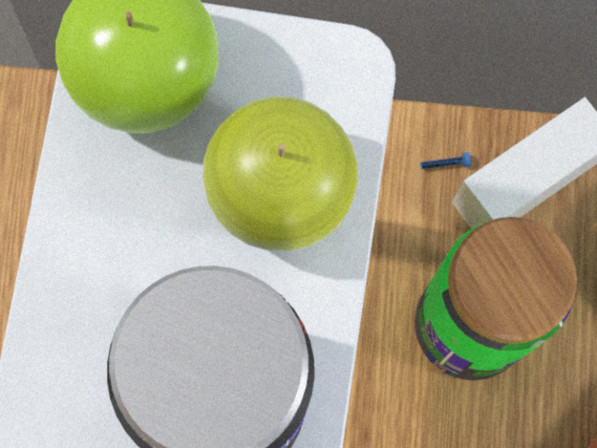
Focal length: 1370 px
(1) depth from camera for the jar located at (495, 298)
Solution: 69.9cm
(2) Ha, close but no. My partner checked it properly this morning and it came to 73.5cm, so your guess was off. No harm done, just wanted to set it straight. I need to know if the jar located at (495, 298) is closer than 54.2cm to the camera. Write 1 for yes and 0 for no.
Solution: 0
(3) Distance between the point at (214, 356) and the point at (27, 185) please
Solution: 45.9cm
